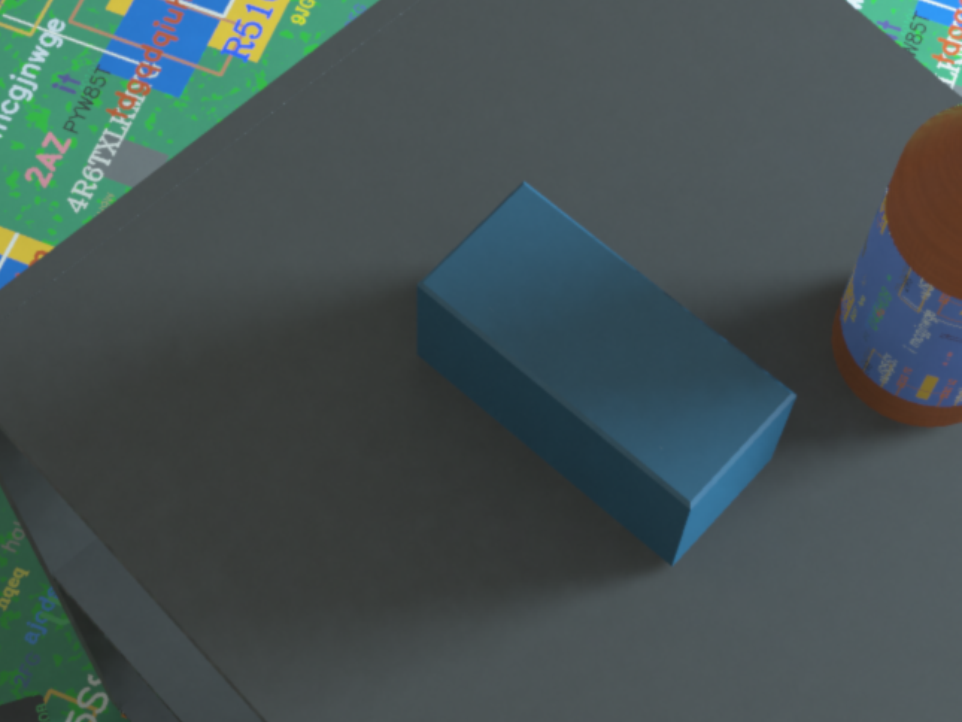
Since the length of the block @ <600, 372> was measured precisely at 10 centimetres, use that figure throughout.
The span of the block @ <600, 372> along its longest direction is 10 centimetres.
